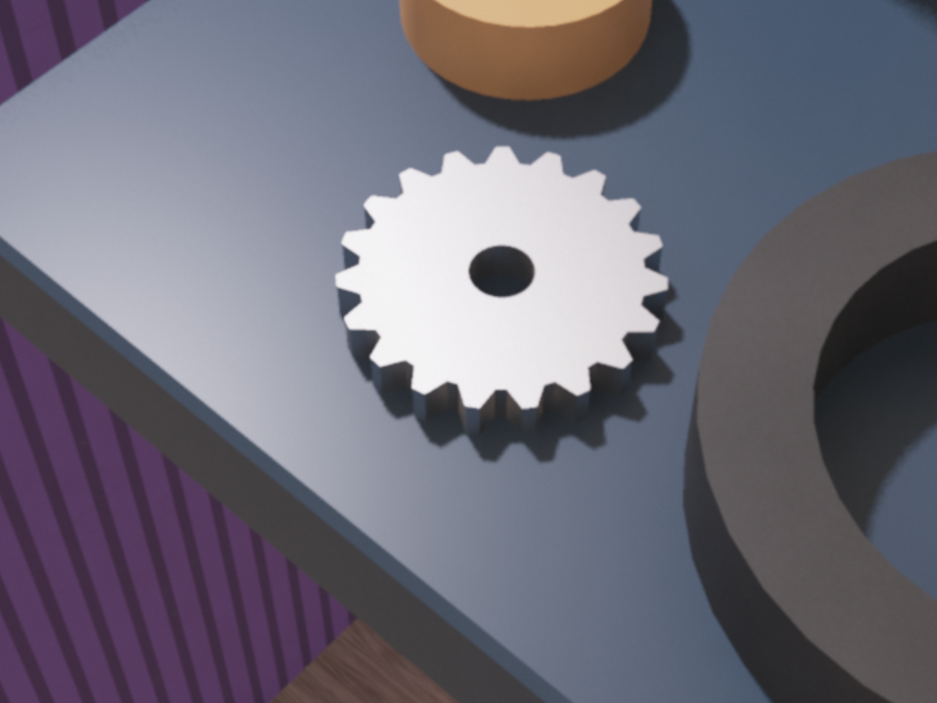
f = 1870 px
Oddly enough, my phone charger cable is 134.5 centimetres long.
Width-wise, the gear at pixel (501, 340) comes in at 5.4 centimetres.
